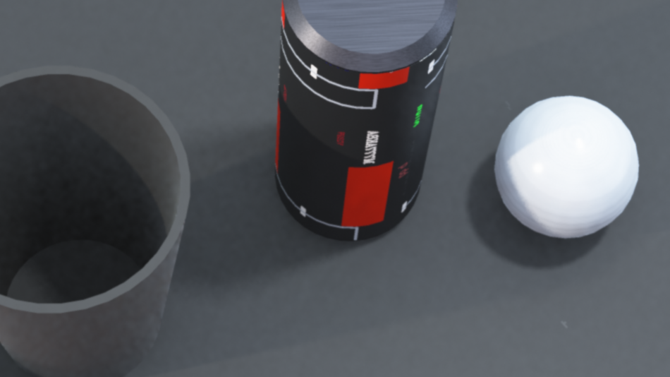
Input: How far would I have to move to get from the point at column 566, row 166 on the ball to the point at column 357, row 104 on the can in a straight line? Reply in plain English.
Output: My estimate is 10 centimeters.
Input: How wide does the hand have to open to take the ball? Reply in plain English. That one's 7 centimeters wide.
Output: I'll go with the given 7 centimeters.
